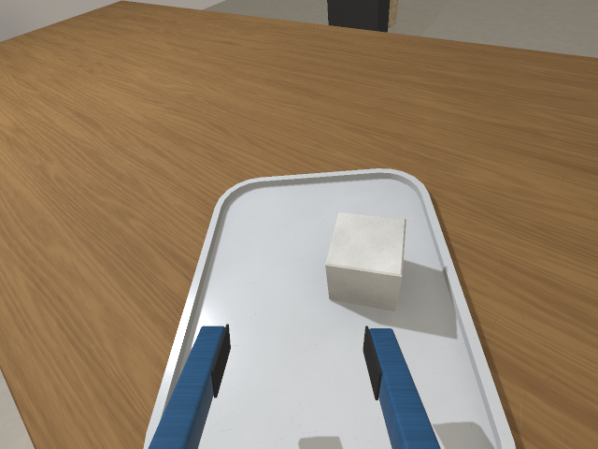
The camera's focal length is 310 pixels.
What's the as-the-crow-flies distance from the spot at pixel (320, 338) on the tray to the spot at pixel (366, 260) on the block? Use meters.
I'd say 0.068 m.
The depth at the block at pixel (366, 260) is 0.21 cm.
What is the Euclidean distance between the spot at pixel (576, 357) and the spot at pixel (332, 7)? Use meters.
approx 2.445 m
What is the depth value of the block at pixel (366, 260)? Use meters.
About 0.207 m, going by the photo. Is 0.21 cm a typo?
